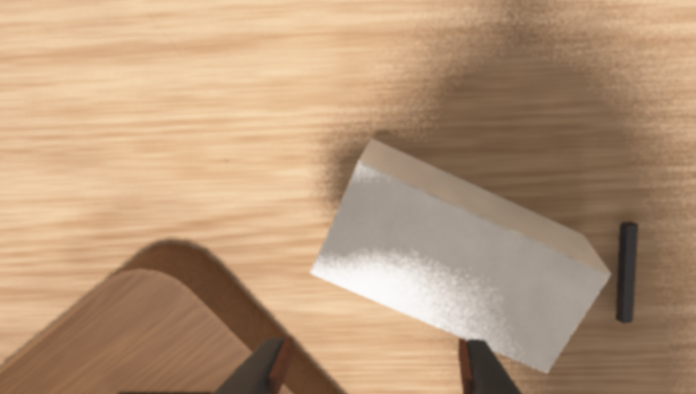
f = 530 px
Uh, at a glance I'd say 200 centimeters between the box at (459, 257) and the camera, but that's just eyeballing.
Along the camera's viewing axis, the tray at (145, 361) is 24.9 centimeters out.
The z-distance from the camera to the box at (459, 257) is 17.5 centimeters.
